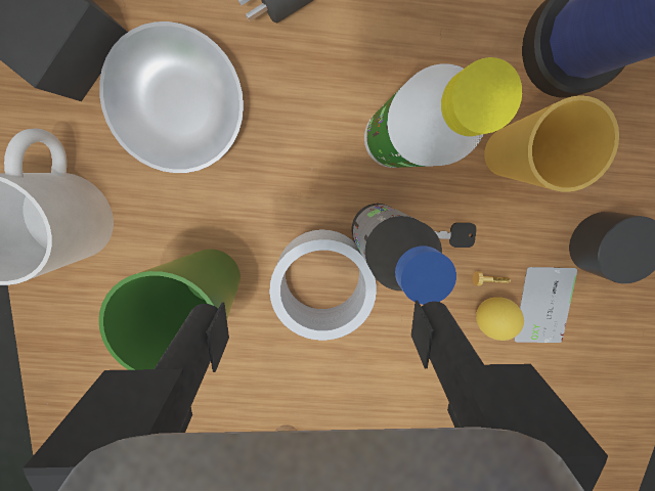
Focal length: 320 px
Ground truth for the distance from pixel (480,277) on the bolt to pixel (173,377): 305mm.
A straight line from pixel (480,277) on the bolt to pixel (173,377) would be 305mm long.
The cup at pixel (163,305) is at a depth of 285mm.
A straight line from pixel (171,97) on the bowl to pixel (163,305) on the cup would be 184mm long.
